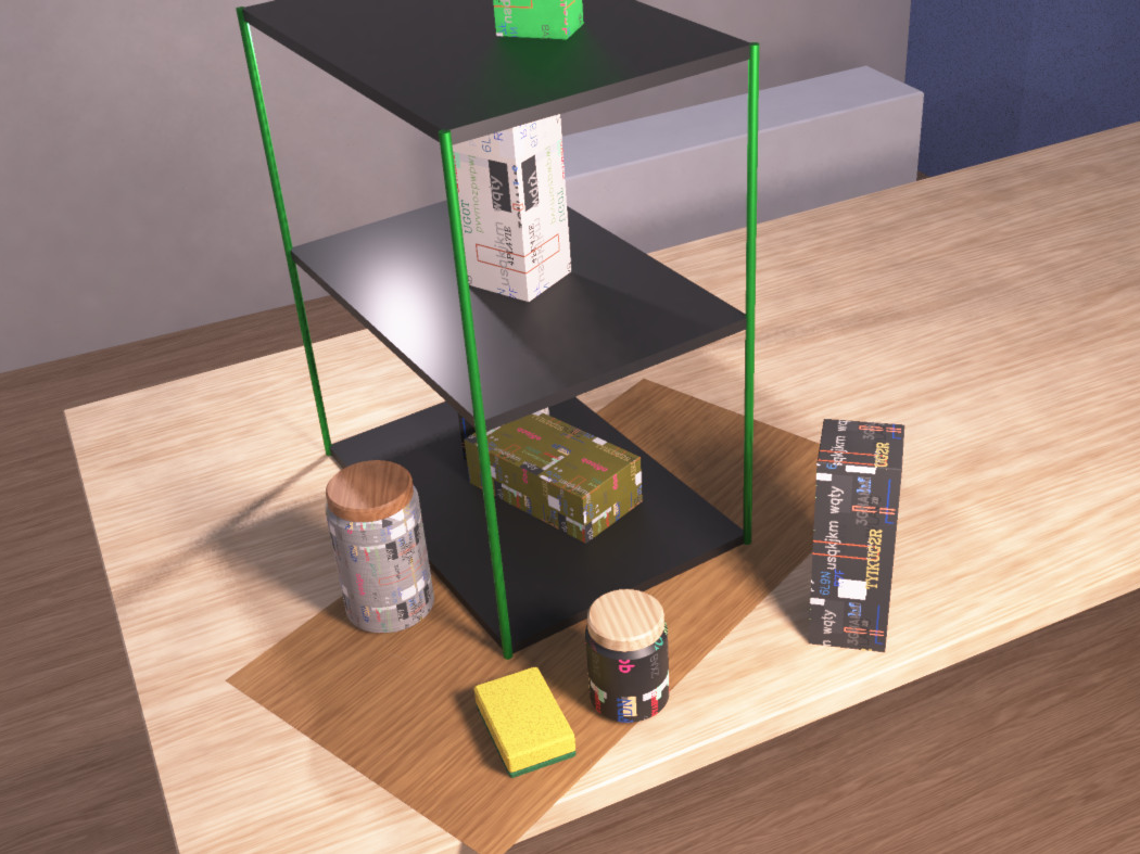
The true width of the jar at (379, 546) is 80 millimetres.
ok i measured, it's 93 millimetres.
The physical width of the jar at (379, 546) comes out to 93 millimetres.
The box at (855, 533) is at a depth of 1293 millimetres.
